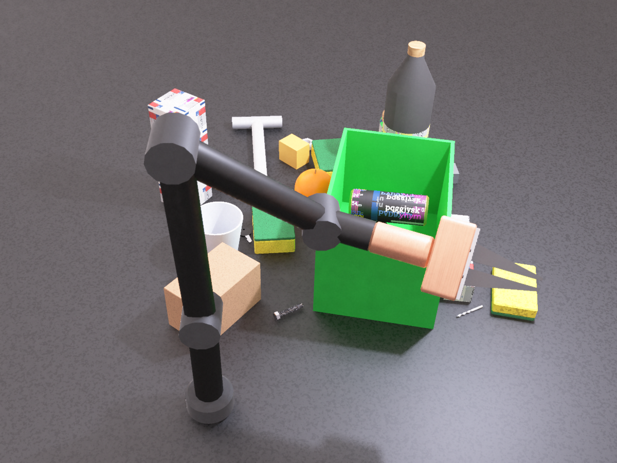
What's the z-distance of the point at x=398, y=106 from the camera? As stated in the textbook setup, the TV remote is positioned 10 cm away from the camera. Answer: The depth is 128.8 cm.
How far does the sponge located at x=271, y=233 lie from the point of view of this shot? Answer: It's about 127.7 cm away.
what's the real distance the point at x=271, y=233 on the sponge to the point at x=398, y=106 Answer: Around 32.5 cm, point to point.
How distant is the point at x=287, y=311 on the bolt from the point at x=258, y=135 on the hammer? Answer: Close to 49.6 cm.
